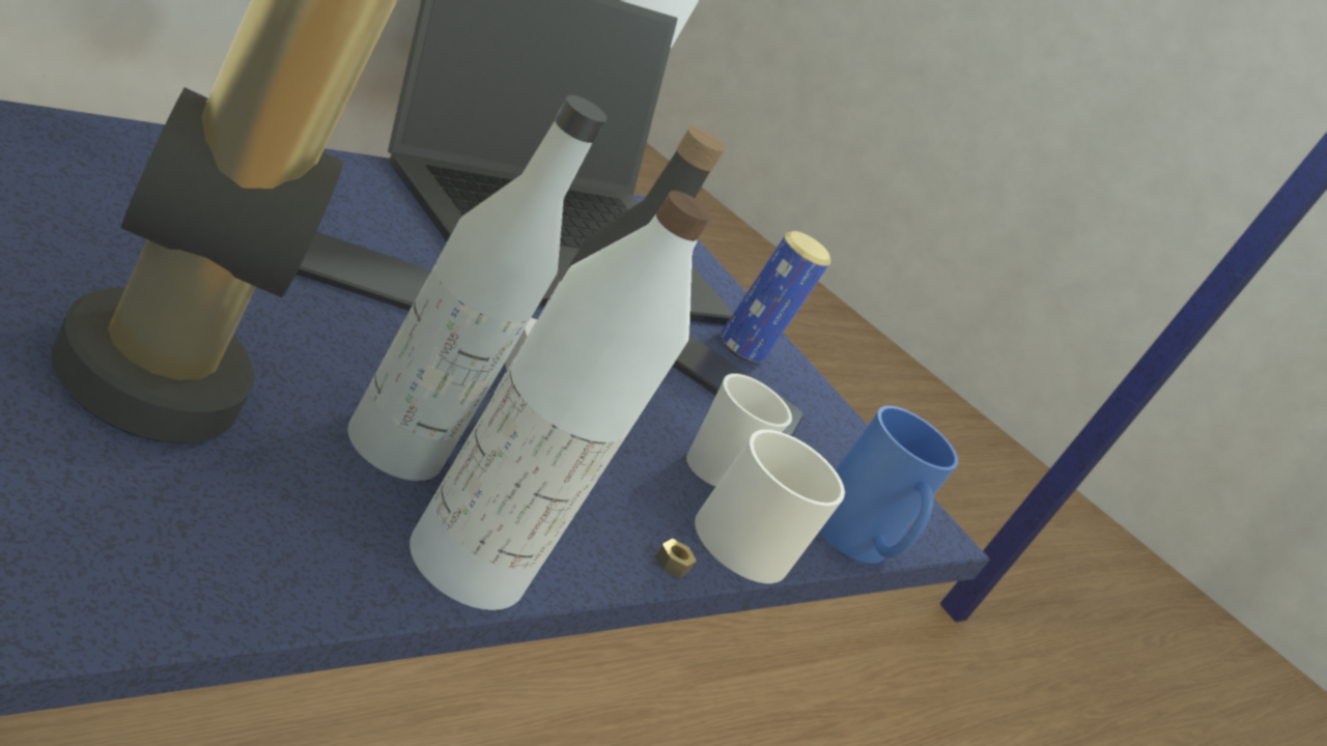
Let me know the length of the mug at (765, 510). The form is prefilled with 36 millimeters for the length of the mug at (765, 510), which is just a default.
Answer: 125 millimeters
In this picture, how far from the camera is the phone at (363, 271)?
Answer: 1322 millimeters
